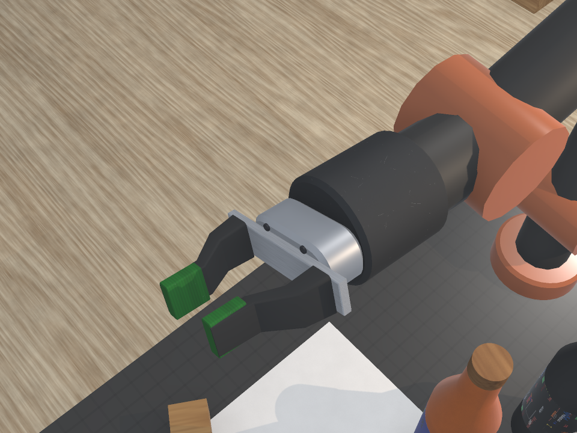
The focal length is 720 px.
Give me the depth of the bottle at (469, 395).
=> about 55 cm
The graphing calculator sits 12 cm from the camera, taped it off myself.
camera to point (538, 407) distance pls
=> about 66 cm
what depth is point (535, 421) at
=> about 67 cm
